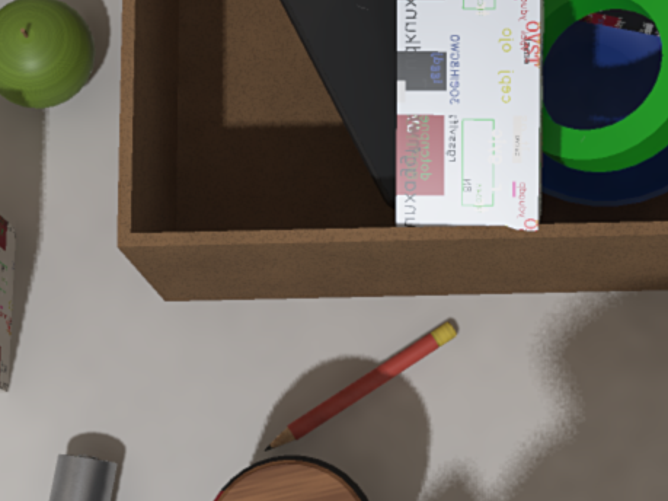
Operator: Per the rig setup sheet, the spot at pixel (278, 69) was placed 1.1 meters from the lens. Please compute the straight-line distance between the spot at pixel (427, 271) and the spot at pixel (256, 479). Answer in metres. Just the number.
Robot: 0.173
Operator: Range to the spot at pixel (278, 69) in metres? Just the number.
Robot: 1.1
